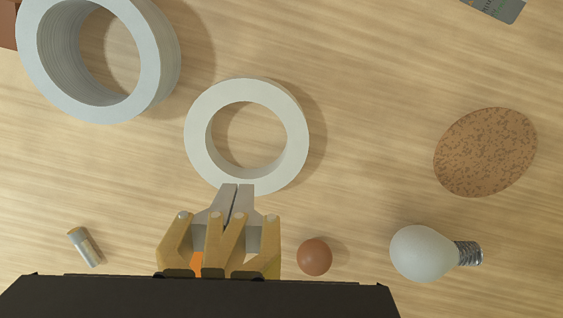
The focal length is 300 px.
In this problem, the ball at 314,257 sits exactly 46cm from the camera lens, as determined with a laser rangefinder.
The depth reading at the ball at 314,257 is 46cm.
